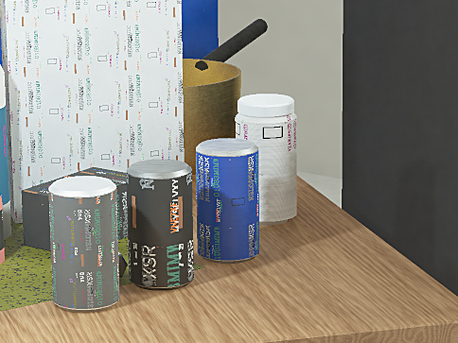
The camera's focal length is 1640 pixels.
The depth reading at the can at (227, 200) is 1.71 meters.
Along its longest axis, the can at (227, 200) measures 0.13 meters.
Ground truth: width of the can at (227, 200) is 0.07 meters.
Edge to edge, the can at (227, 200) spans 0.07 meters.
